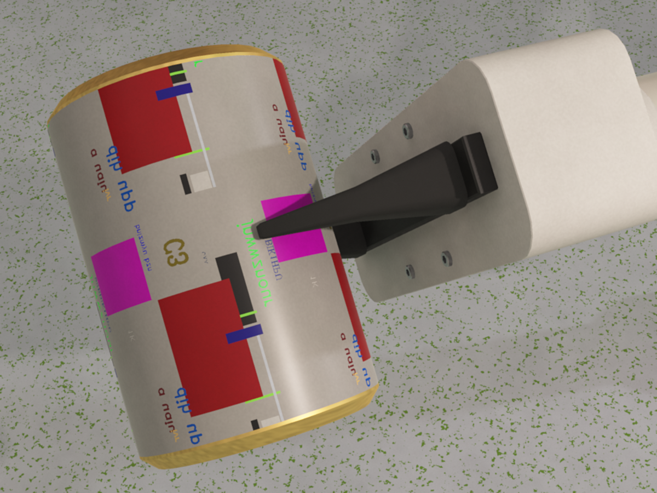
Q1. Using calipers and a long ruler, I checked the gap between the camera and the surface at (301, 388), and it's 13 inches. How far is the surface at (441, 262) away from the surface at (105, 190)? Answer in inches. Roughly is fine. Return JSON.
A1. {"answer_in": 5}

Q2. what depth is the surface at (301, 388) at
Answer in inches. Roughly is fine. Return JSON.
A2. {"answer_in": 13}

